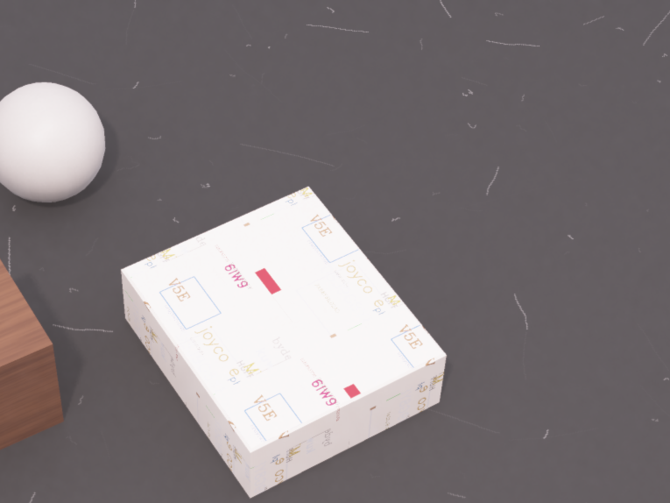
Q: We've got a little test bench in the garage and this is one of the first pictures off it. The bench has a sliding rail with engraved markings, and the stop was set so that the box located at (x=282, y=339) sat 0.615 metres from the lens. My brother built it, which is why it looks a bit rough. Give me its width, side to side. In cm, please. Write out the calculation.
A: Distance = 61.5 cm (your figure)
Edge pixels: (184, 402), (376, 269)
Size in the image = √((376 − 184)² + (402 − 269)²) = 234 px
Focal length ≈ 1770 px
Physical size = distance × size in the image ÷ focal length = 61.5 × 234 ÷ 1770 = 8.1 cm
